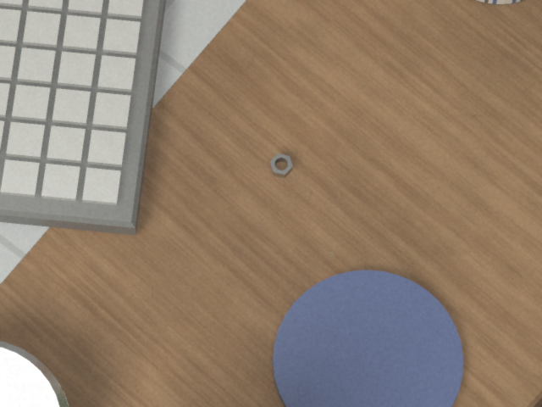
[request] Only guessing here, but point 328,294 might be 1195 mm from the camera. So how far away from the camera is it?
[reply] Around 1122 mm.
